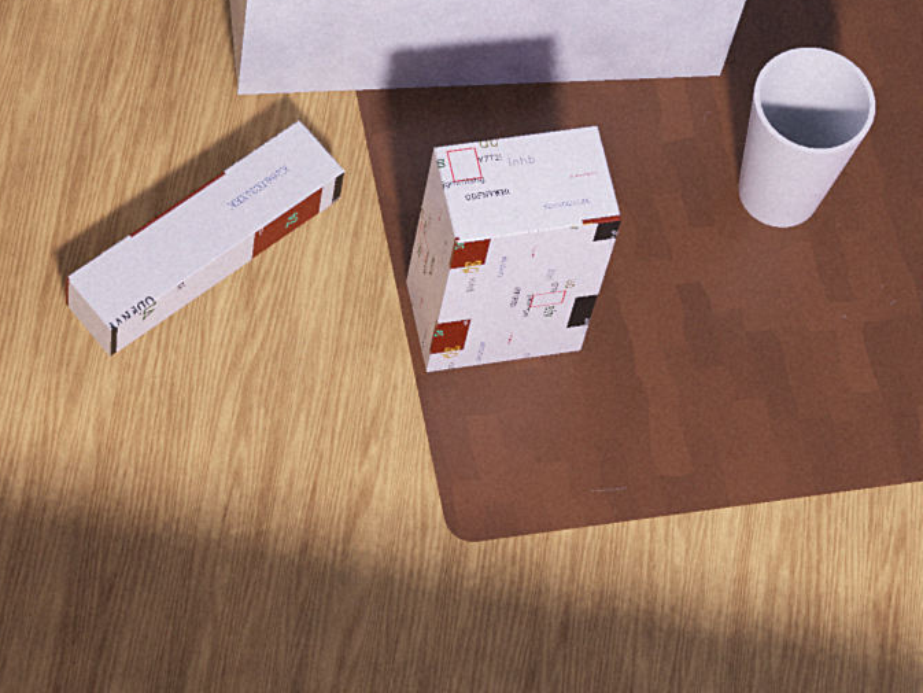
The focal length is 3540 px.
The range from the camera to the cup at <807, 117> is 2.13 m.
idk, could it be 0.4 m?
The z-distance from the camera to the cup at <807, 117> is 2.13 m.
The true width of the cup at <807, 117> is 0.06 m.
